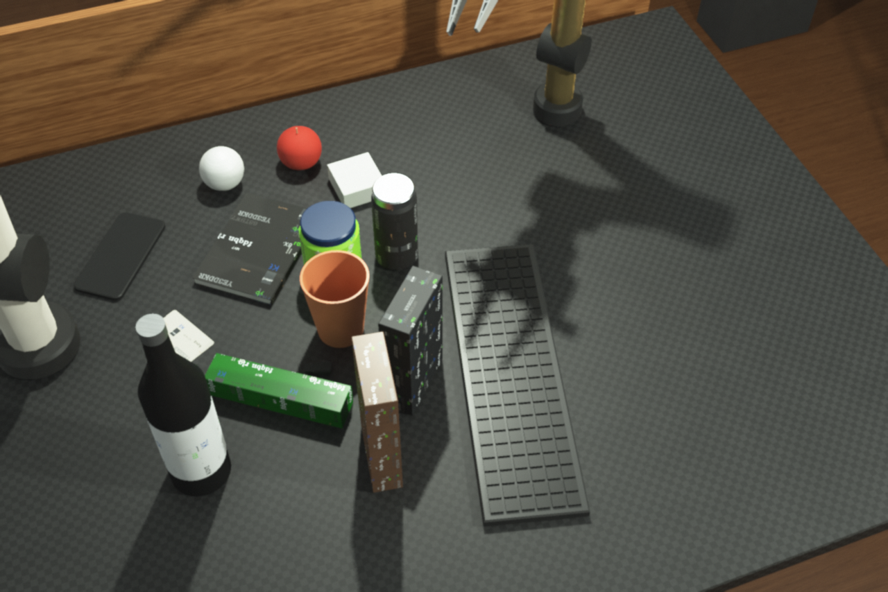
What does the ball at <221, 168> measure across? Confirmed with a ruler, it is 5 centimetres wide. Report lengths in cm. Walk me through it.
True span ≈ 5.0 cm (from the question)
No estimate is needed, so the answer is 5.0 cm.
